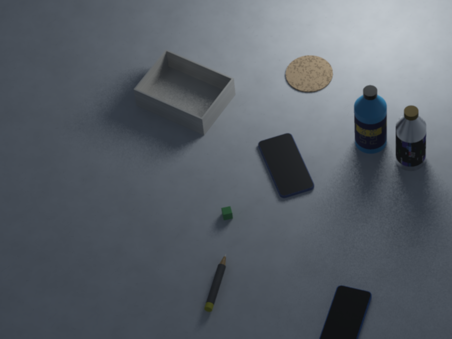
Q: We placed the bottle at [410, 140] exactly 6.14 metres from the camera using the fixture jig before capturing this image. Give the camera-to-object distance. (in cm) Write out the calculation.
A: Depth ≈ 614.0 cm (your figure)
So the depth is 614.0 cm.
